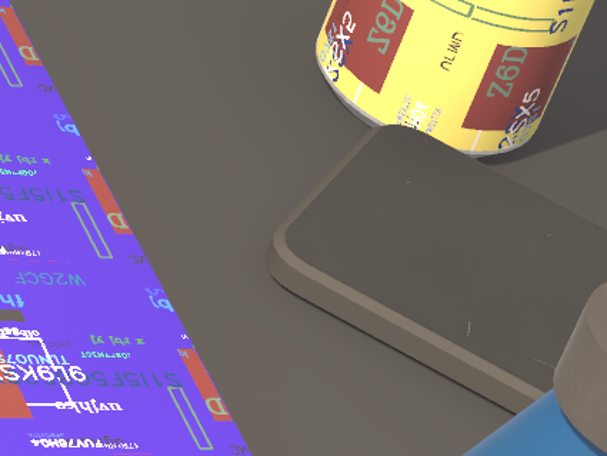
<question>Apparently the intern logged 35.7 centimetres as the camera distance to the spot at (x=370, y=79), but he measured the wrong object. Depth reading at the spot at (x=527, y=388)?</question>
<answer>approx. 75.9 centimetres</answer>
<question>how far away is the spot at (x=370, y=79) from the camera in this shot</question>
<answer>approx. 82.7 centimetres</answer>
